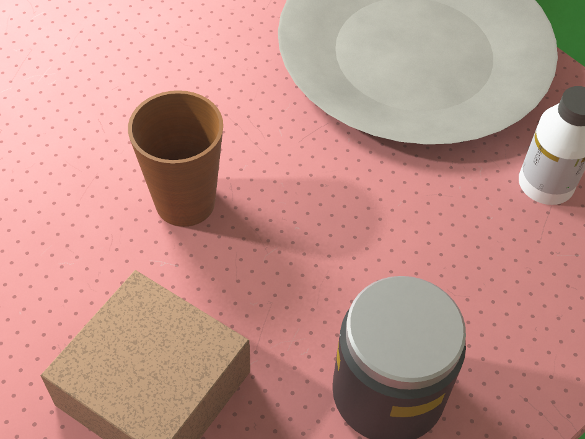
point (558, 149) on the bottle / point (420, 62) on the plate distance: 191 mm.
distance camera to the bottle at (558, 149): 706 mm.
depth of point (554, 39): 841 mm.
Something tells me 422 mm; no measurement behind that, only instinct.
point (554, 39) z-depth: 841 mm.
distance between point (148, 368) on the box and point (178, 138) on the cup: 204 mm.
